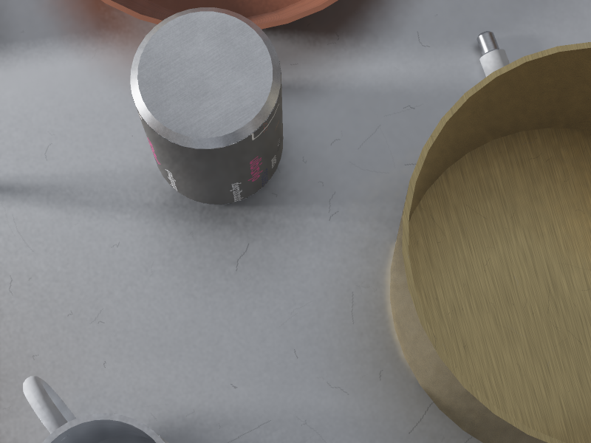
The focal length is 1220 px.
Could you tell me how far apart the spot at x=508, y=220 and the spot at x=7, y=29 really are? about 312 mm
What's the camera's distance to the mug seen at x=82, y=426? about 582 mm
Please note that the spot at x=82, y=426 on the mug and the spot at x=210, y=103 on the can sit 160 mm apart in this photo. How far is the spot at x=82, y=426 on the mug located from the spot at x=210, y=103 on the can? 160 mm
